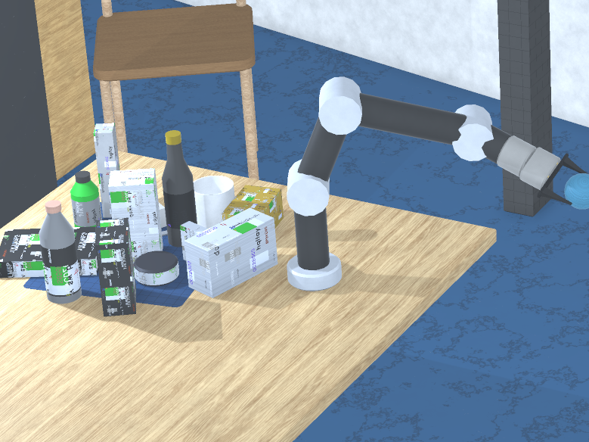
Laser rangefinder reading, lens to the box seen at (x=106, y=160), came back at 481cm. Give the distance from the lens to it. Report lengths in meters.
4.81
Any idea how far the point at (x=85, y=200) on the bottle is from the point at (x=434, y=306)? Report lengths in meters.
1.66
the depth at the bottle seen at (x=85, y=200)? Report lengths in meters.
4.78
